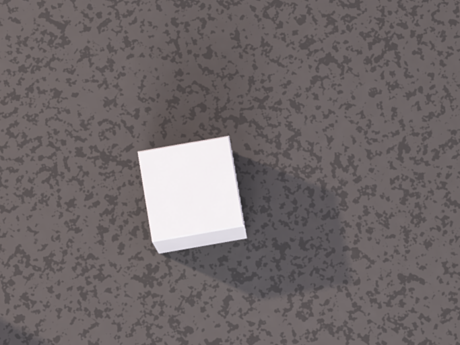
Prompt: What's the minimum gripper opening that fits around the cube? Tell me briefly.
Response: The span of the cube from edge to edge is 2.7 centimeters.

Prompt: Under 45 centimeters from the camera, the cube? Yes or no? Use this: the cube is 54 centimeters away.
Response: no

